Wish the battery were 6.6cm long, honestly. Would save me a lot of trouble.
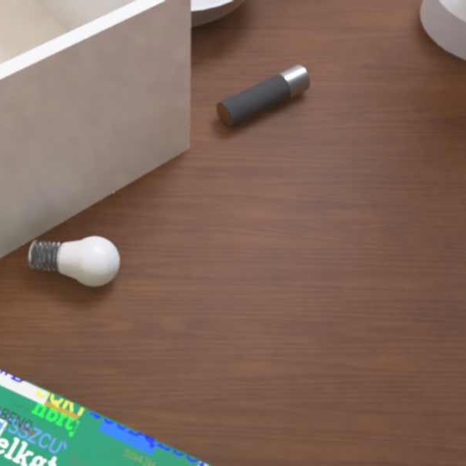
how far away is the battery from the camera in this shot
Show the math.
Physical size ≈ 6.7 cm
Edge pixels: (219, 117), (307, 74)
Size in pixels = √((307 - 219)² + (117 - 74)²) = 98 px
Focal length ≈ 610 px
Distance from the camera = focal length · physical size / size in pixels = 610 · 6.7 / 98 = 41.7 cm
